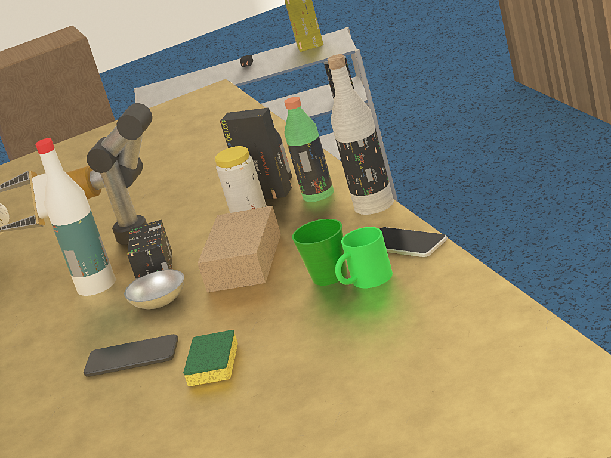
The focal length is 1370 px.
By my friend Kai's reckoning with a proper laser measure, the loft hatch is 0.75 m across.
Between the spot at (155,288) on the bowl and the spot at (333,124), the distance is 0.44 m.
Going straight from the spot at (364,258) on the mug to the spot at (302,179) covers 0.42 m.
